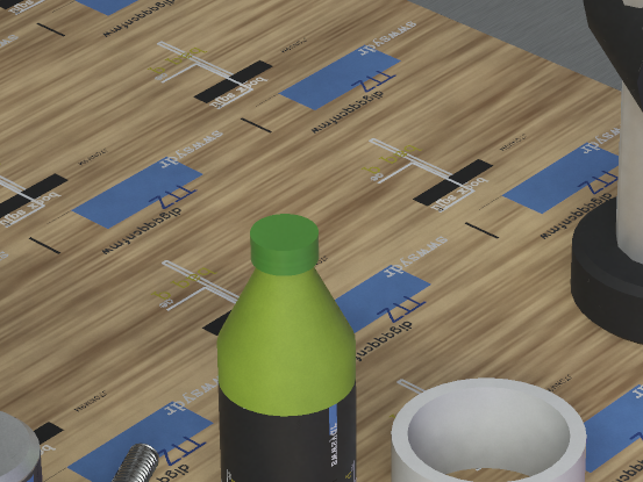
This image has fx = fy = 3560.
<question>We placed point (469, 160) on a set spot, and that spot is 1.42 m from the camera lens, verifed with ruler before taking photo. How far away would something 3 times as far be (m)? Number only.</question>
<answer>4.26</answer>
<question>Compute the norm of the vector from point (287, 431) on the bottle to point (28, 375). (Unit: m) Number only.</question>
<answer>0.19</answer>
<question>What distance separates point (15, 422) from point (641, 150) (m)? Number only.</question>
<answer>0.28</answer>
